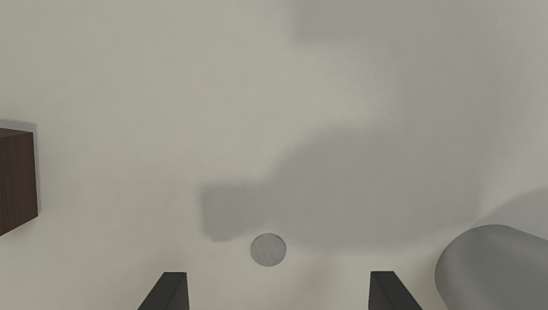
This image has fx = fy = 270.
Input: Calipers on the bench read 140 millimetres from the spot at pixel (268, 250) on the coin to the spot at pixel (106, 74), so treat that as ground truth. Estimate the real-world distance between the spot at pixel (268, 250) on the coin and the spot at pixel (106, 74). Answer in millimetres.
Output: 140
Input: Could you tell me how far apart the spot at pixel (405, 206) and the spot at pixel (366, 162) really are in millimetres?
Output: 39
